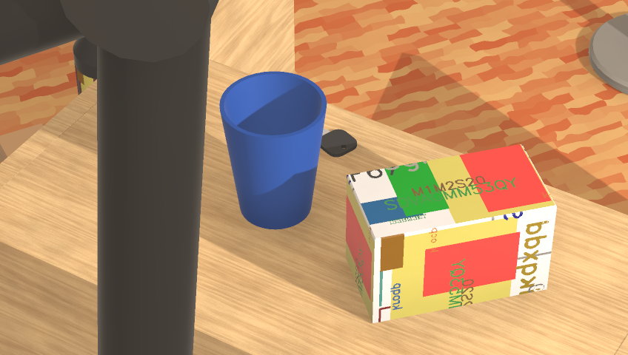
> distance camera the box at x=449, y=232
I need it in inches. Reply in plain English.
I'd estimate 41.2 inches.
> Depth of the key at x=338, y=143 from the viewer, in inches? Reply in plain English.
It's about 47.8 inches away.
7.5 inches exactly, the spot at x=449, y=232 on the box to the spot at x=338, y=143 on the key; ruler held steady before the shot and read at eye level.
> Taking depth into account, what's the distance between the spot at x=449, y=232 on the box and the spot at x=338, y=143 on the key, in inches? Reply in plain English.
Straight line: 7.5 inches.
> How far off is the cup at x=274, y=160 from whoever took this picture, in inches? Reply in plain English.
43.3 inches.
